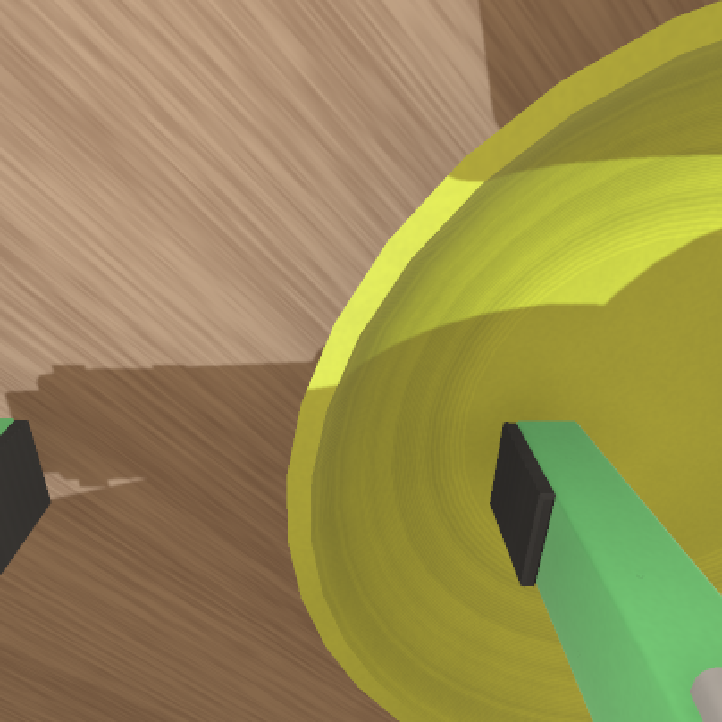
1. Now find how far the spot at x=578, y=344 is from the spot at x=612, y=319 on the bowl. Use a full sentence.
The direct distance between the spot at x=612, y=319 on the bowl and the spot at x=578, y=344 works out to 0.6 centimetres.
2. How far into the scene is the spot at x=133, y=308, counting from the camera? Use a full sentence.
The range from the camera to the spot at x=133, y=308 is 8.5 centimetres.
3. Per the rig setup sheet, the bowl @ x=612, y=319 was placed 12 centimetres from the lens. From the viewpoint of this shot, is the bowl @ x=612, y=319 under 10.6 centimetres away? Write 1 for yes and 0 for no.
0
